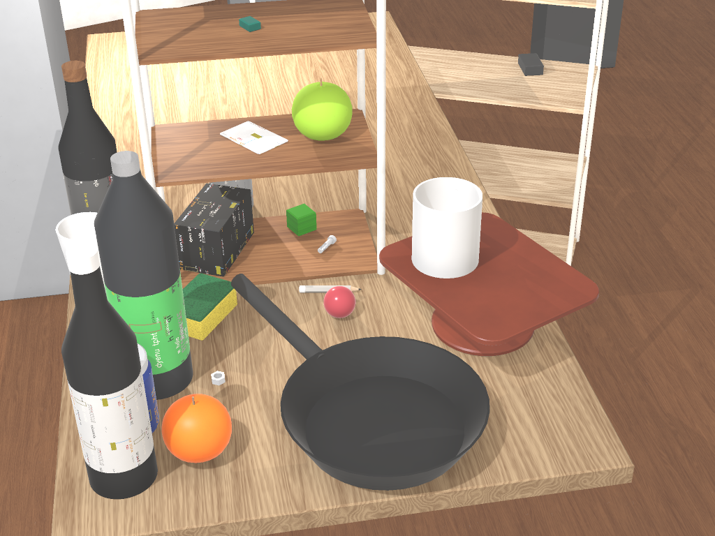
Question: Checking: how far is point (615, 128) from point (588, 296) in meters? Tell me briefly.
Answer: The Euclidean distance from point (615, 128) to point (588, 296) measures 2.37 meters.

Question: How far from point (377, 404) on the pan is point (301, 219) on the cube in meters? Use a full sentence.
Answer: The straight-line distance between point (301, 219) on the cube and point (377, 404) on the pan is 0.39 meters.

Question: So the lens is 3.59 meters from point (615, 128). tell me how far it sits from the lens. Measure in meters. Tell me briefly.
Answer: The z-distance from the camera to point (615, 128) is 3.59 meters.

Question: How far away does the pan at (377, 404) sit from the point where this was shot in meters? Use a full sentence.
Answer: The pan at (377, 404) has a depth from the camera of 1.3 meters.

